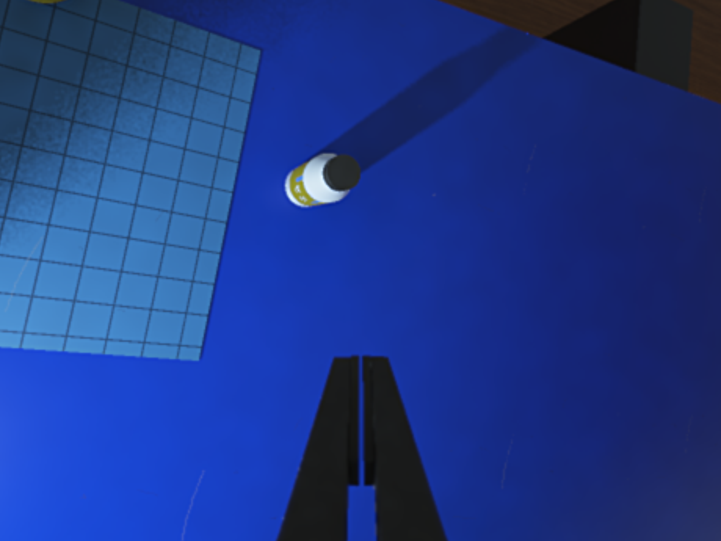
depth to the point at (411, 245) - 51 cm.
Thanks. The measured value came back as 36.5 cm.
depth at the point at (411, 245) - 36.5 cm.
